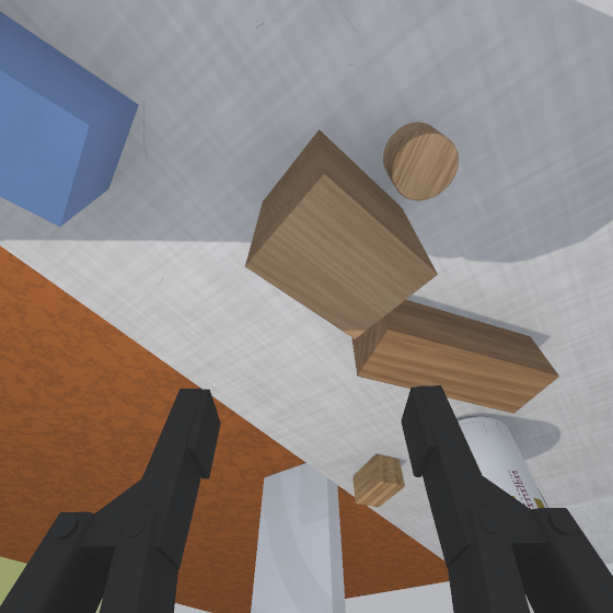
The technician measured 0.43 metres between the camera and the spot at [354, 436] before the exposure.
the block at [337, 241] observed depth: 0.166 metres
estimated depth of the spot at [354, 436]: 0.43 metres
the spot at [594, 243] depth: 0.262 metres
